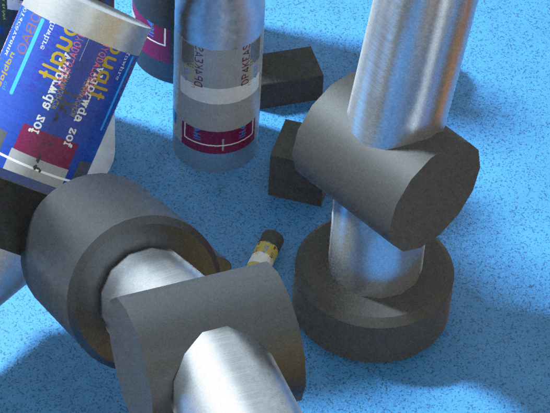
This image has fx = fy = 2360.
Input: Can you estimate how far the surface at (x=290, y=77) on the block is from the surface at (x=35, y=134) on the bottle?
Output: 252 mm
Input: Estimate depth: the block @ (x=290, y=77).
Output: 1379 mm
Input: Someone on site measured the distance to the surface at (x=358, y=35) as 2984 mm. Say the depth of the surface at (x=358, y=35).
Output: 2984 mm
